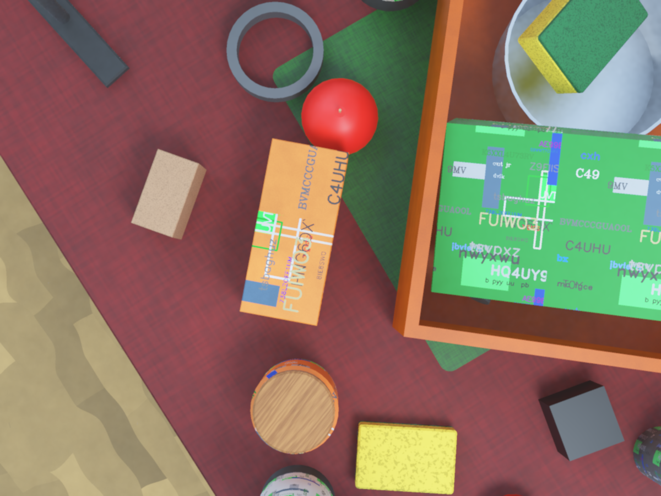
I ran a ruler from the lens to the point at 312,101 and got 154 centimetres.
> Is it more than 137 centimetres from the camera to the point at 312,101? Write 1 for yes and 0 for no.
1
